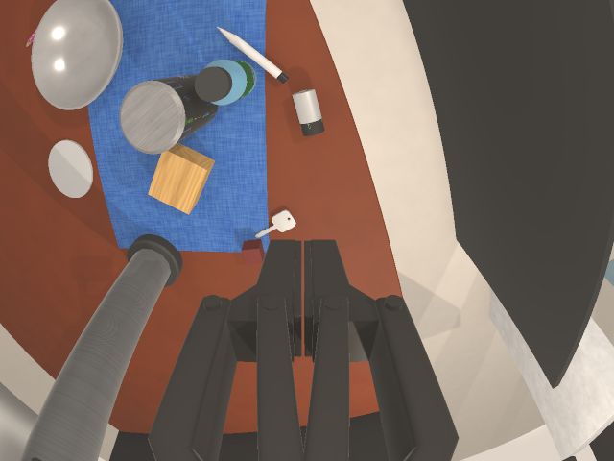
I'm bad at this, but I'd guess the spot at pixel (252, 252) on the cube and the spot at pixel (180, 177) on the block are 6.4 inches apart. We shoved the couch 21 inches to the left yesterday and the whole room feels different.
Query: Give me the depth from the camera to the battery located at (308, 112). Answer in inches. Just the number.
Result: 12.7
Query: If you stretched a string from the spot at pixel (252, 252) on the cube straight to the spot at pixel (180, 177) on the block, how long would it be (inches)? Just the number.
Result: 5.4
